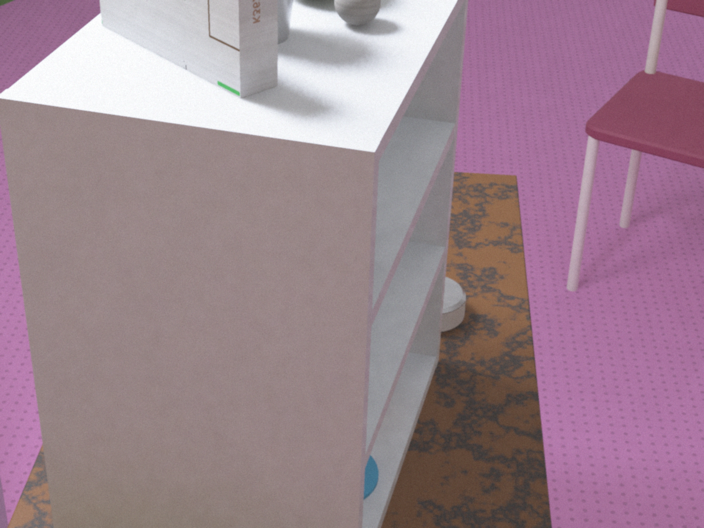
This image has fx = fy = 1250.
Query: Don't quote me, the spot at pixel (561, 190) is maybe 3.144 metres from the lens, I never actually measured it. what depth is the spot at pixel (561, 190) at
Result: 3.63 metres.
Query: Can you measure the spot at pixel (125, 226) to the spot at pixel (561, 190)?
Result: 2.79 metres.
